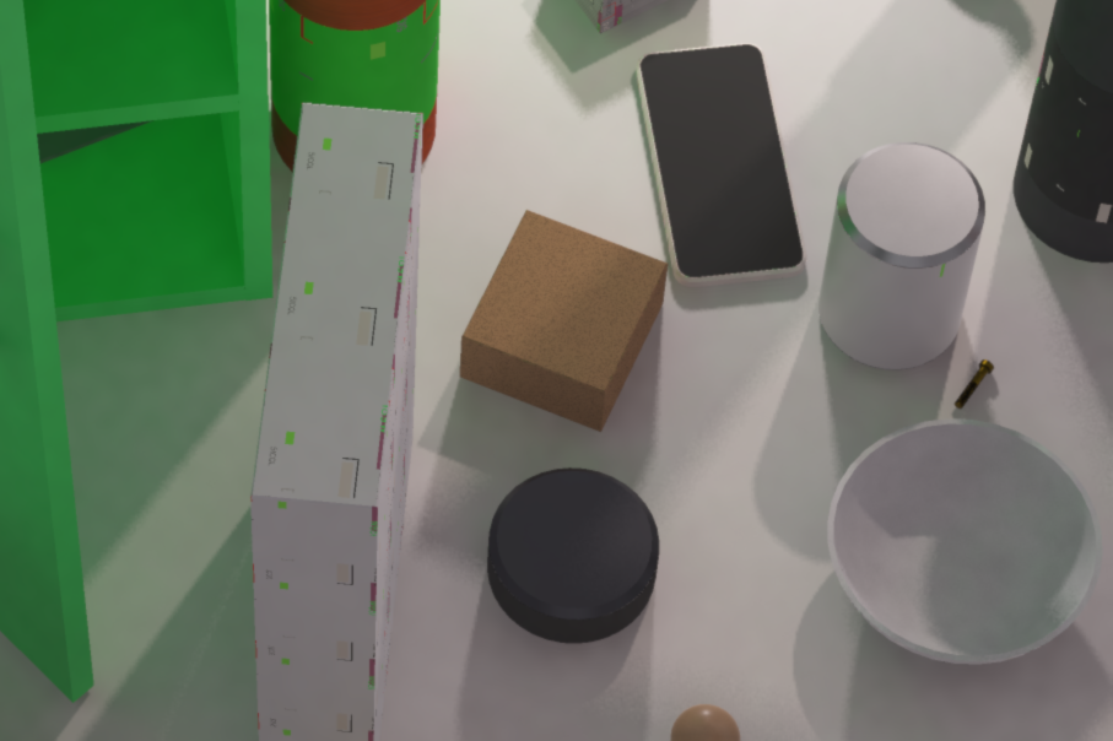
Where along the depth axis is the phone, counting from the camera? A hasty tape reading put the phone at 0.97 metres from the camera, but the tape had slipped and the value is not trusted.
About 2.38 metres from the camera.

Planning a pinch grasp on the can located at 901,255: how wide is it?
Probably around 0.07 metres.

